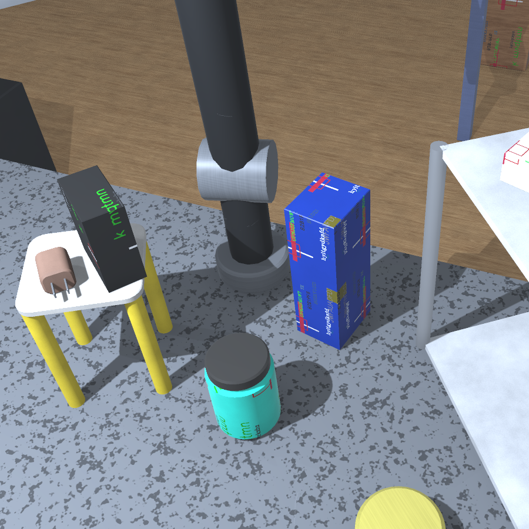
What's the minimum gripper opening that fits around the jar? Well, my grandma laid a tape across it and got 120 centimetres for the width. 120 centimetres can't be right. It looks like about 6.9 centimetres.
